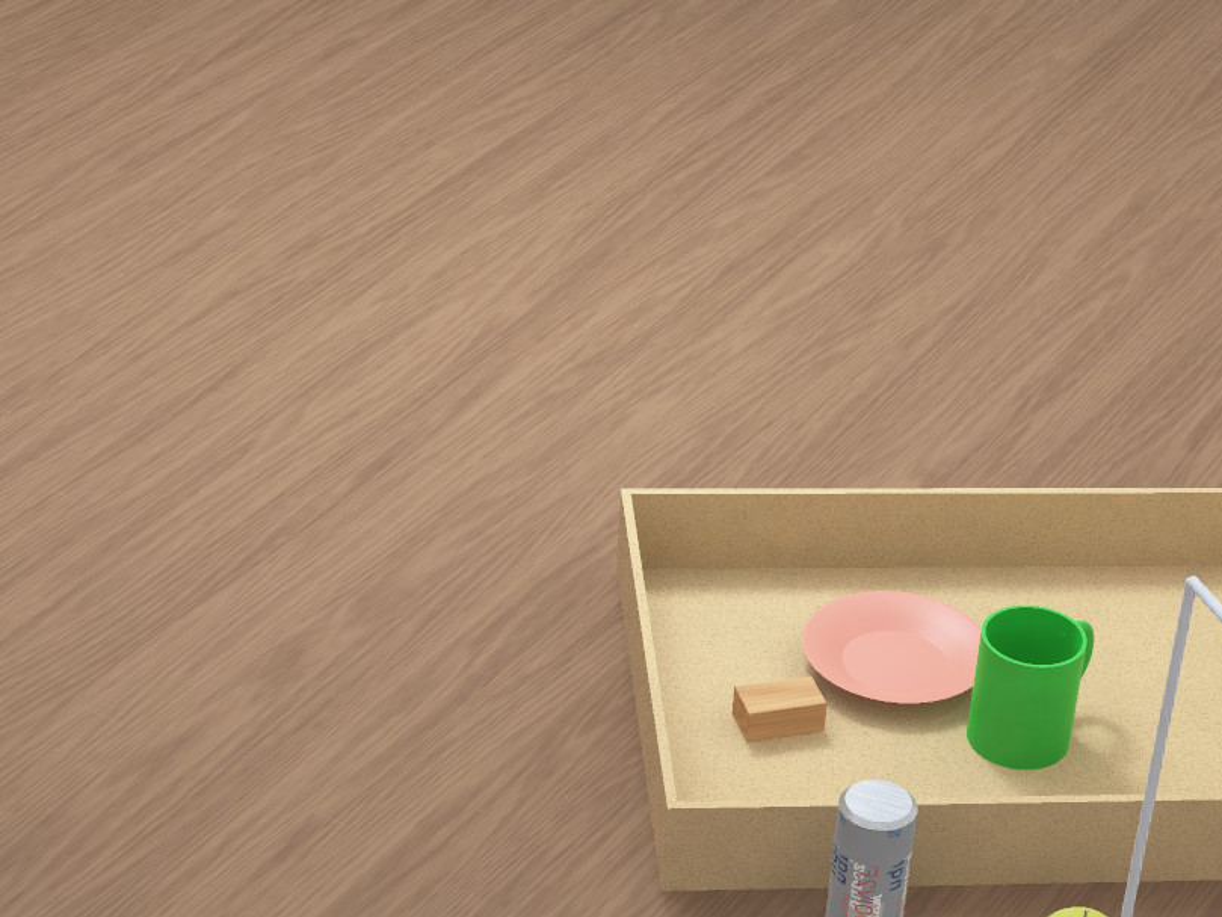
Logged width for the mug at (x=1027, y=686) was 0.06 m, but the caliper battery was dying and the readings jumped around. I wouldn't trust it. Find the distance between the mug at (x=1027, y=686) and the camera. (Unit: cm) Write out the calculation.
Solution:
Physical span ≈ 7.7 cm
Endpoints: (974, 674), (1076, 699)
Span in pixels = √((1076 - 974)² + (699 - 674)²) = 105 px
Focal length ≈ 3080 px
Distance from the camera = focal length × physical span / span in pixels = 3080 × 7.7 / 105 = 225.9 cm
